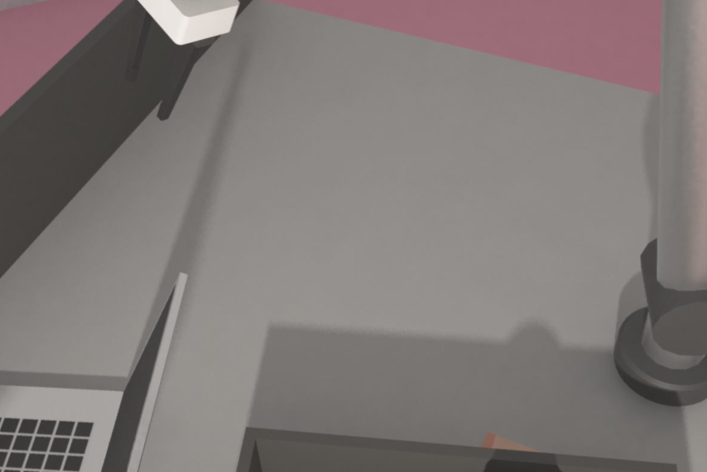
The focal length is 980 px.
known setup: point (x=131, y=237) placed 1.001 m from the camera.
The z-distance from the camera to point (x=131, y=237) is 1.001 m.
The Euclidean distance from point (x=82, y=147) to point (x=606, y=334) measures 0.565 m.
